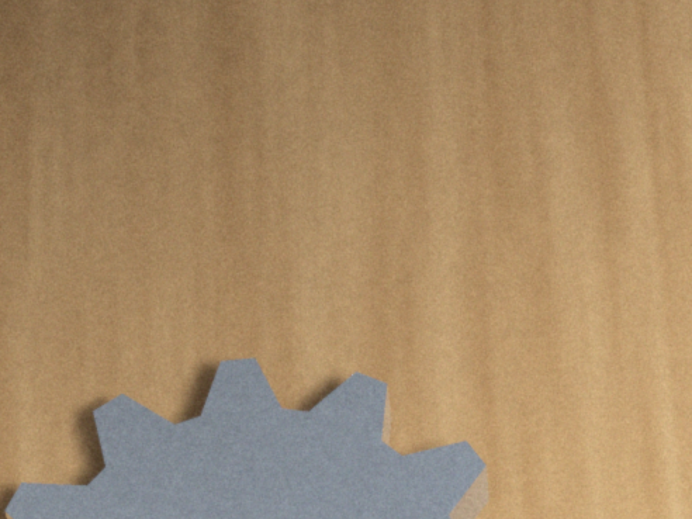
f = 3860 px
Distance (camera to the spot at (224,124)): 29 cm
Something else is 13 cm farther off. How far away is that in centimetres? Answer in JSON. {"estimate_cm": 42}
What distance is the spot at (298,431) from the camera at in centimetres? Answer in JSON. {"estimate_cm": 27}
